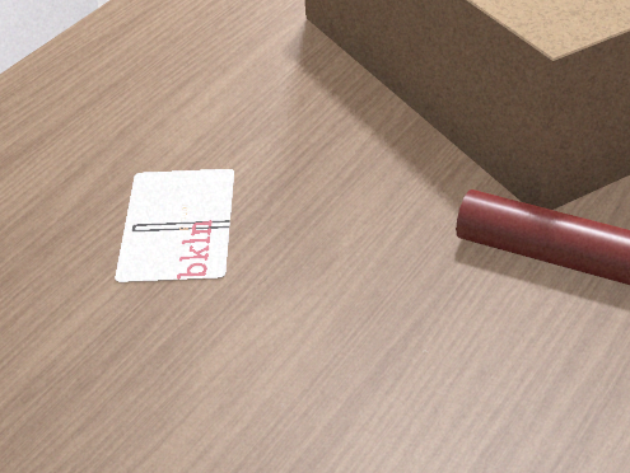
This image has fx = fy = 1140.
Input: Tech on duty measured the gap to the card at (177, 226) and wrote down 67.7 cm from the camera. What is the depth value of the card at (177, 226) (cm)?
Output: 67.7 cm
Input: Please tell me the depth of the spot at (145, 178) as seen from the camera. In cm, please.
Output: 71.4 cm
